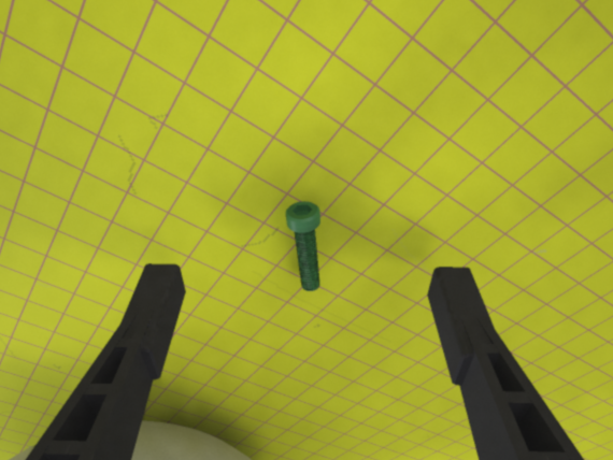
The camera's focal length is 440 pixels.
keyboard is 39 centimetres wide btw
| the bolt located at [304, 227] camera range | 12 centimetres |
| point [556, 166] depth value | 12 centimetres |
